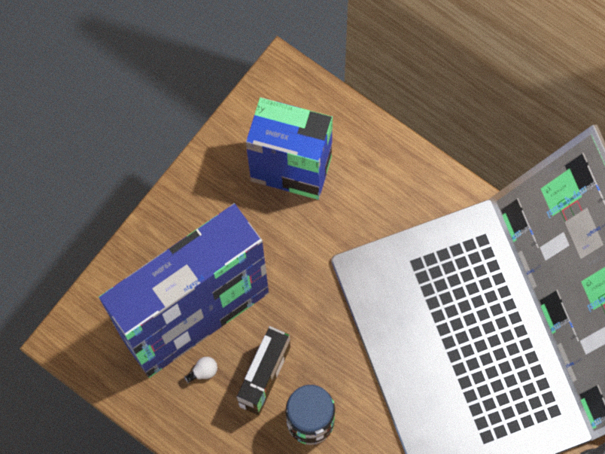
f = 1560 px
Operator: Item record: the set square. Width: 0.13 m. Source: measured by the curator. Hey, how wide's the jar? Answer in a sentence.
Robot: Edge to edge, the jar spans 0.06 m.
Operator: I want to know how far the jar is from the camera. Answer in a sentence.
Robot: Relative to the camera, the jar sits at a depth of 1.94 m.
